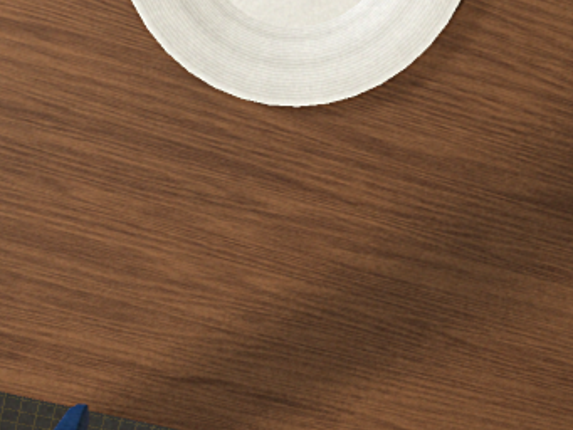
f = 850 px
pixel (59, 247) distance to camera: 47.4 centimetres
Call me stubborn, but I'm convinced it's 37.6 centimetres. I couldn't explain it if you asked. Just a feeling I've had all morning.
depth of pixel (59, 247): 47.4 centimetres
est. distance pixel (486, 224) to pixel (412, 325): 7.8 centimetres
